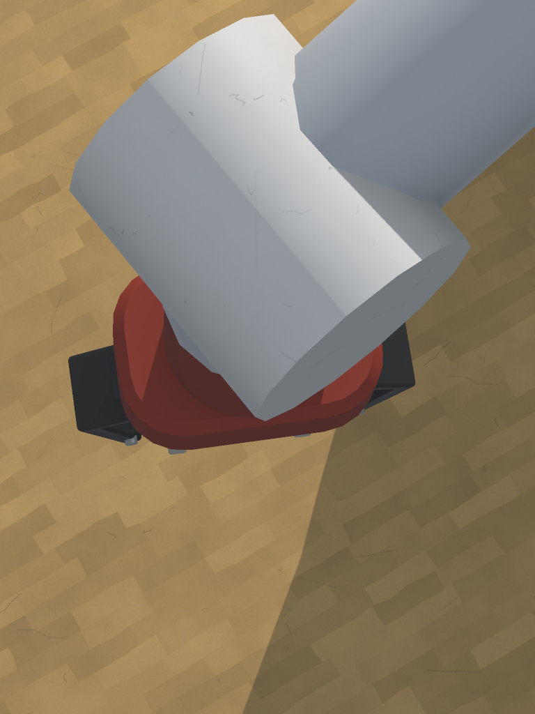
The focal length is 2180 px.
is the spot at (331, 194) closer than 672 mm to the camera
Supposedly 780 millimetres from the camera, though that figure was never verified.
yes
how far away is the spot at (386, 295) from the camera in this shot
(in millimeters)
569 mm
